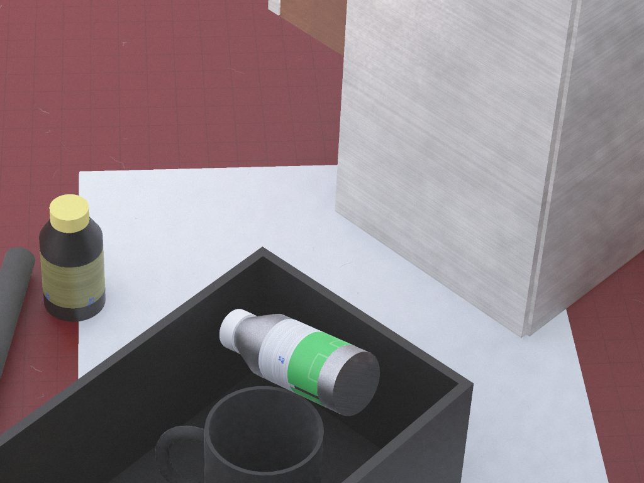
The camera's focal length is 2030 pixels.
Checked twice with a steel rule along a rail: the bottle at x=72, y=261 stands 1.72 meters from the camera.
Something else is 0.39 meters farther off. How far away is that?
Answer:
2.11 meters
